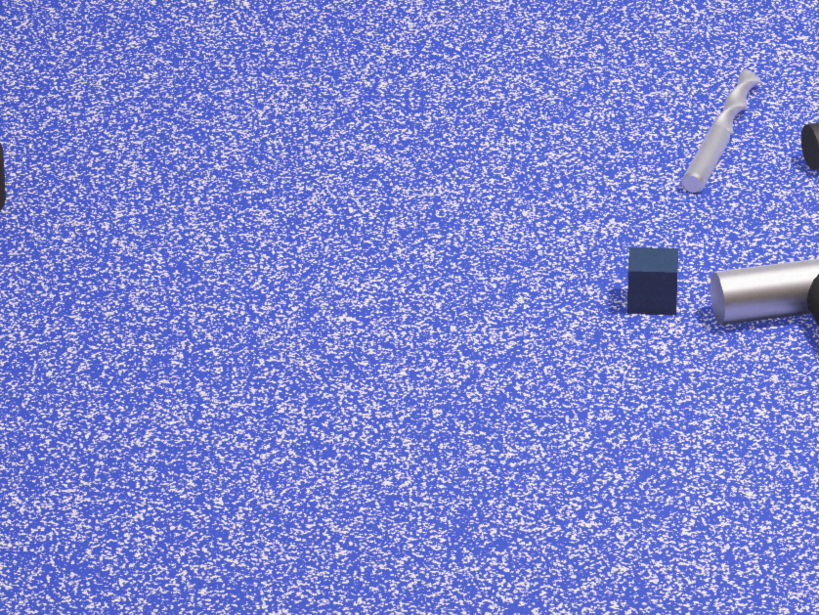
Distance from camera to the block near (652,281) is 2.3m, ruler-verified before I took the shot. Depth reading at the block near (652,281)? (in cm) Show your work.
Distance from the camera = 230.0 cm (your figure)
There's nothing to calculate: the depth is 230.0 cm.
